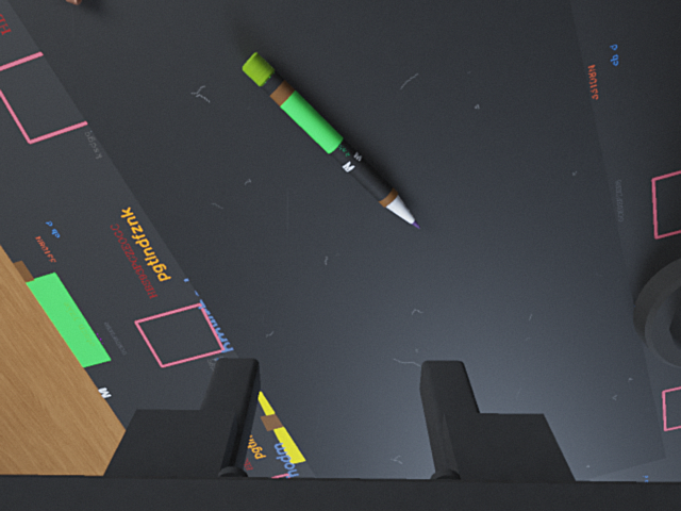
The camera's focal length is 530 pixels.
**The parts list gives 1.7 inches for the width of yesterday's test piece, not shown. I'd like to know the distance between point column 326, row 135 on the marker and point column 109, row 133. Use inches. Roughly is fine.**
Roughly 5 inches.

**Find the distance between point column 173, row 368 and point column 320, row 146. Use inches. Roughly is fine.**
About 8 inches, straight-line.

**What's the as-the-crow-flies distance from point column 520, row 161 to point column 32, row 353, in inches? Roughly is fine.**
It comes to 63 inches.

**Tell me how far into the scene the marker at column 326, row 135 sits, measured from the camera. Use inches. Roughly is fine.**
I'd estimate 13 inches.

